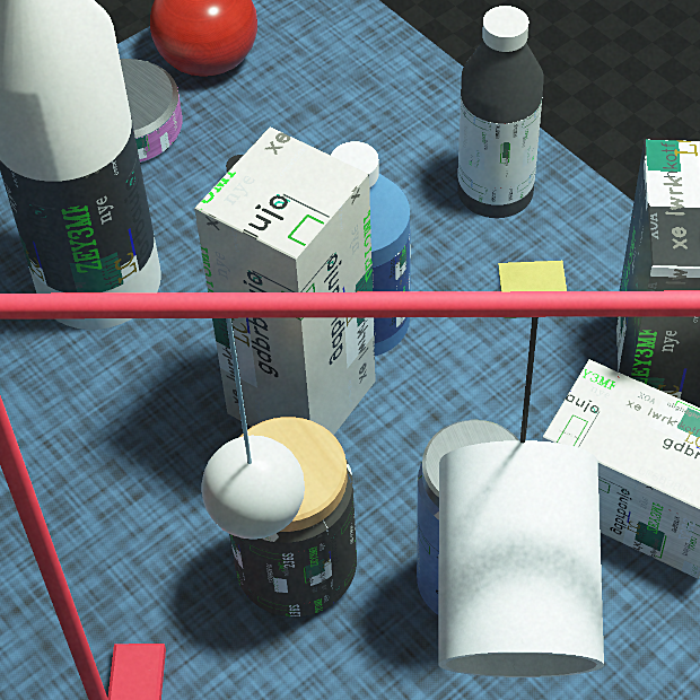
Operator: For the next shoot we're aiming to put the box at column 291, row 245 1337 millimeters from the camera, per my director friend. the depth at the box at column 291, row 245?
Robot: Looks like 908 millimeters.
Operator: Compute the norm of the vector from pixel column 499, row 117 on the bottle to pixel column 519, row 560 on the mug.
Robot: Roughly 525 millimeters in a straight line.
